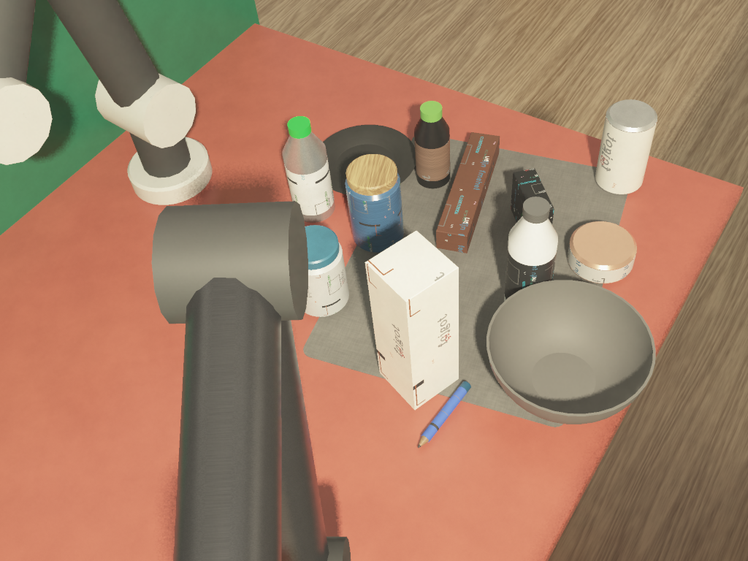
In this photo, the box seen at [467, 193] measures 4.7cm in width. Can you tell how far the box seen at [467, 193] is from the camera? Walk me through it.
Real span = 4.7 cm (as stated)
Edge pixels: (452, 187), (484, 197)
Span in the image = sqrt((484 - 452)^2 + (197 - 187)^2) = 34 px
Focal length: about 830 px
Distance = focal length * real span / span in the image = 830 * 4.7 / 34 = 114.7 cm
